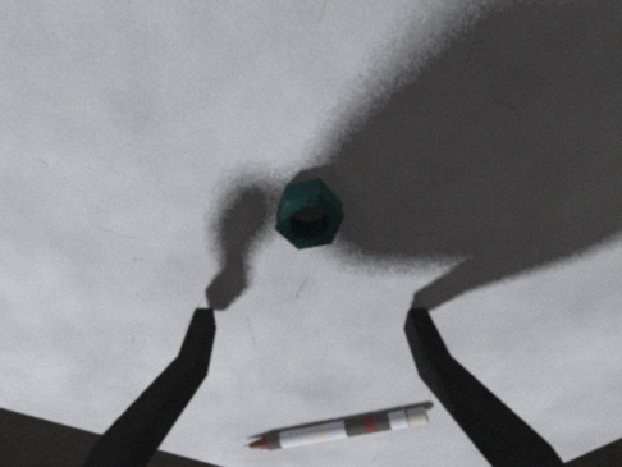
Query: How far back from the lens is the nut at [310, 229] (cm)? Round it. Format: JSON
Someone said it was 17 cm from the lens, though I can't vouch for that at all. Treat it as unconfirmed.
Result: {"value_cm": 14}
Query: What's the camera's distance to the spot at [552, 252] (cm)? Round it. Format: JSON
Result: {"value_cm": 15}
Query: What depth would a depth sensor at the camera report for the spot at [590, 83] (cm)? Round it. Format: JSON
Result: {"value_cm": 12}
